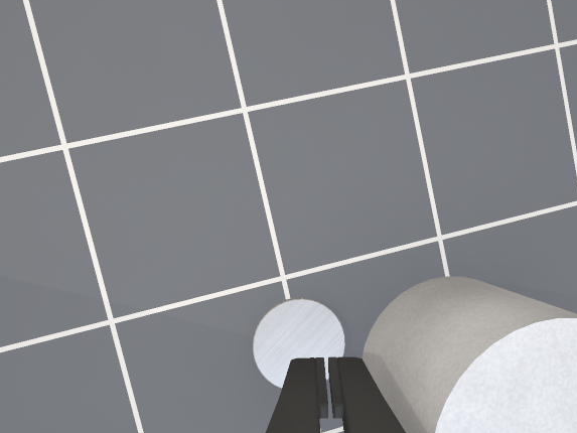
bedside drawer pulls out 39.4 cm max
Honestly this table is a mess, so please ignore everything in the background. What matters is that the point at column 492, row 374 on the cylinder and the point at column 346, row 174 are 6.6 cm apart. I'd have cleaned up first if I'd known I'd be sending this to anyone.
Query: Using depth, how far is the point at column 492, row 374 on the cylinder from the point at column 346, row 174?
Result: From what you told me, 6.6 cm.
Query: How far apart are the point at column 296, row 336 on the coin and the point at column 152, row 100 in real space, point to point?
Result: Straight line: 7.8 cm.
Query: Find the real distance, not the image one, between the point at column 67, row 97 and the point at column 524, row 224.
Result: 13.9 cm
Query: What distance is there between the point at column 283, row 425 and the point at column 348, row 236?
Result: 5.9 cm
